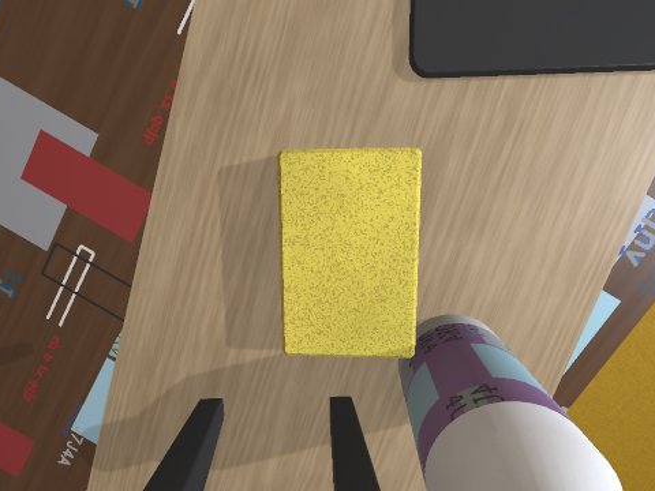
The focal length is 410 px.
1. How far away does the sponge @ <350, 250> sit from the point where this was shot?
209mm
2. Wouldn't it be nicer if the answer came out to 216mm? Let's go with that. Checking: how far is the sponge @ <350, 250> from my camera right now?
209mm
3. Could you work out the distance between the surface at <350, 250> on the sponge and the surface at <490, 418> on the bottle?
97mm
